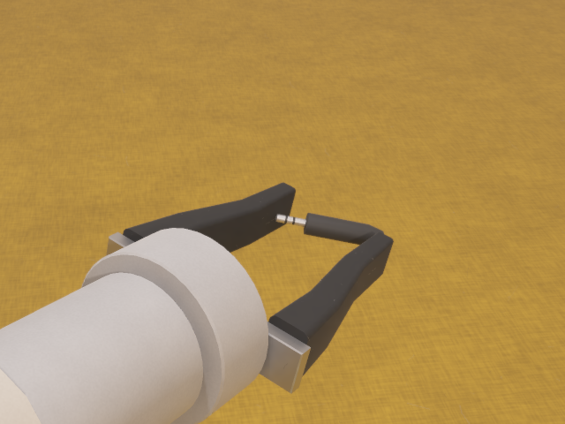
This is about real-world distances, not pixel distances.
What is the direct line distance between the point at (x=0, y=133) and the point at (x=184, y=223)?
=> 28.4 in
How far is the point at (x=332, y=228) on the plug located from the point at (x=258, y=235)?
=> 1.3 in
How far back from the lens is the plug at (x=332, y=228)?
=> 15.5 in
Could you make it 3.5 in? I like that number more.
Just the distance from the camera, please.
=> 15.5 in
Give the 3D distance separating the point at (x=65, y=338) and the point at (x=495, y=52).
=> 46.7 in
